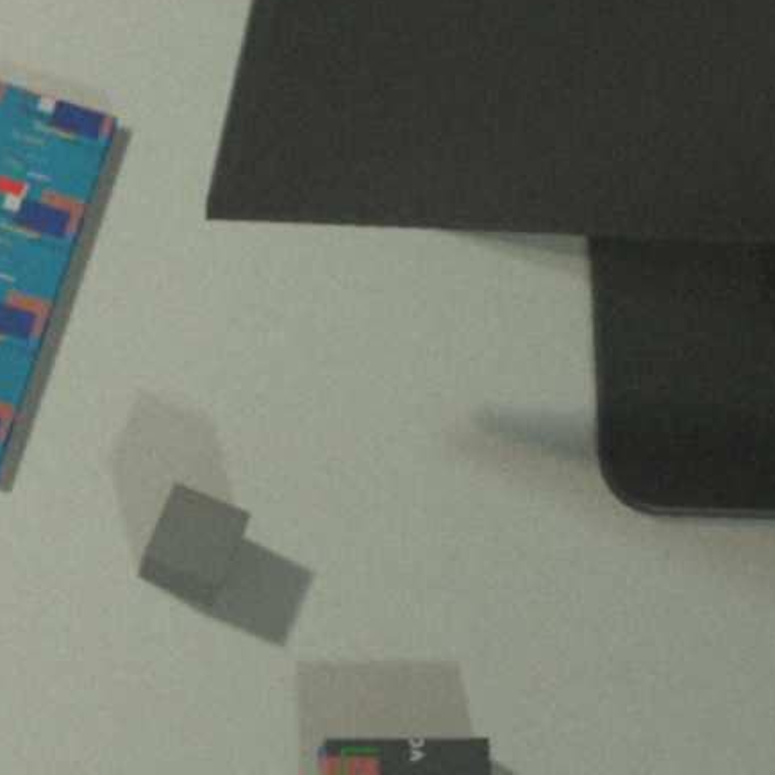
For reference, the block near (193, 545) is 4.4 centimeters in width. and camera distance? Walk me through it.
Real span: about 4.4 cm (from the question)
Endpoints: (156, 528), (231, 560)
Apparent span = sqrt((231 - 156)^2 + (560 - 528)^2) = 82 px
Focal length: about 2730 px
Distance from the camera = focal length * real span / apparent span = 2730 * 4.4 / 82 = 146.5 cm
